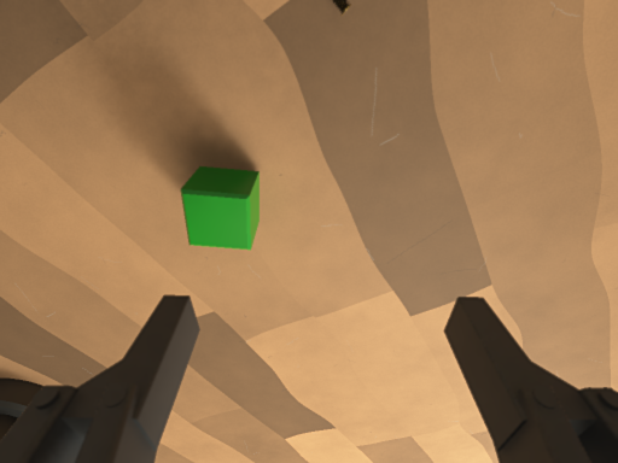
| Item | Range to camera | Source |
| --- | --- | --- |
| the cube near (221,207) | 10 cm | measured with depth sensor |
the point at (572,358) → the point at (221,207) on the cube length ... 21.6 cm.
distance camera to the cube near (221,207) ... 10 cm.
